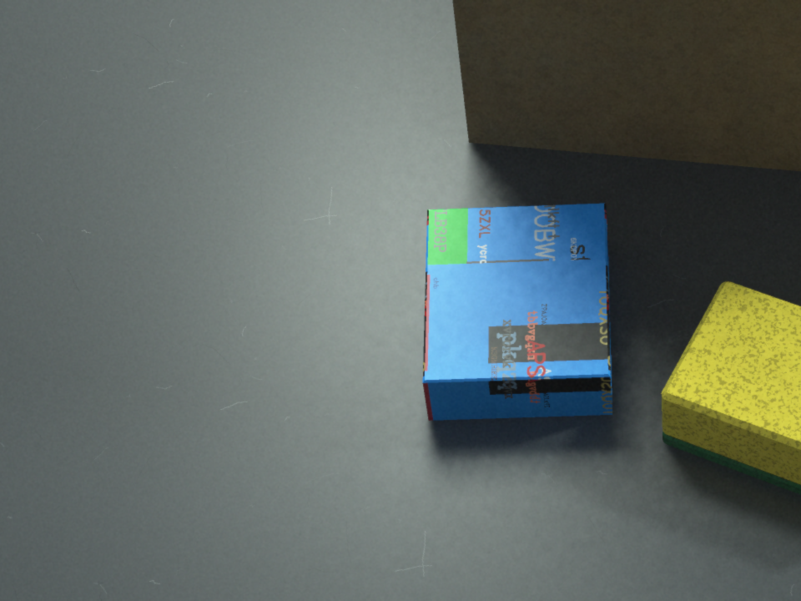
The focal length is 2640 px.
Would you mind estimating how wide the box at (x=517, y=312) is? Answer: About 7.2 centimetres.
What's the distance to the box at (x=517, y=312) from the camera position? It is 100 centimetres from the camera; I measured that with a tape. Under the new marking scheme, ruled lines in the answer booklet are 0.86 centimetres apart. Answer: 100 centimetres.
